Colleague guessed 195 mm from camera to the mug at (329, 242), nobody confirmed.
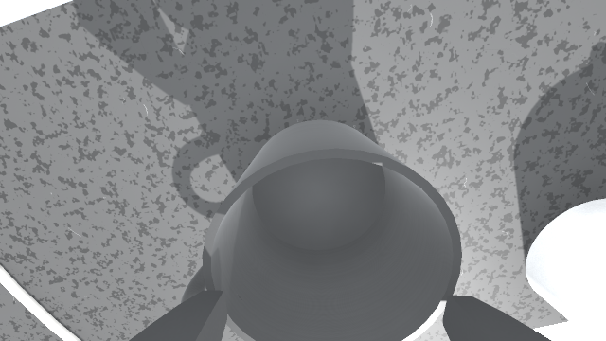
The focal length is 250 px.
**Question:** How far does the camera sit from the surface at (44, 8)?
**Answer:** Roughly 136 mm from the viewpoint.

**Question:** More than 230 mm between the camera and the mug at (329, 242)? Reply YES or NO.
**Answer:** NO

